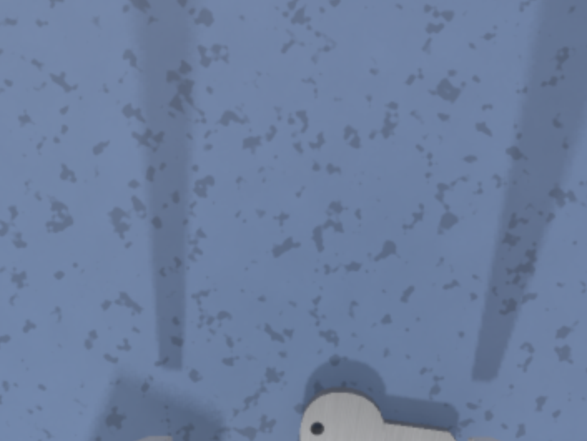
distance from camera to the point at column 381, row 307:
0.152 metres
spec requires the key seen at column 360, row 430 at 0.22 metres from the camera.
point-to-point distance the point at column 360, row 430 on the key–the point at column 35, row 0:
0.144 metres
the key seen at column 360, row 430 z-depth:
0.153 metres
